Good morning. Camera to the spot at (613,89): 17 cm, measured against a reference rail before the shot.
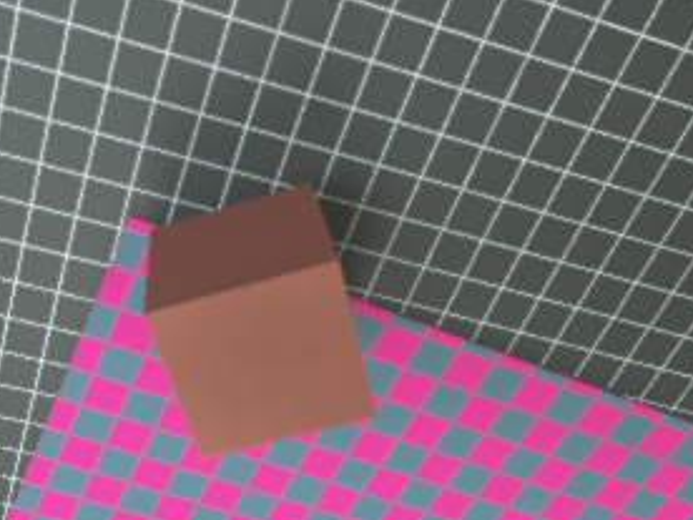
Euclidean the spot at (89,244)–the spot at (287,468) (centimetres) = 8
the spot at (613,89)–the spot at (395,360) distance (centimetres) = 7
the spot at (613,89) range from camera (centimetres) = 17
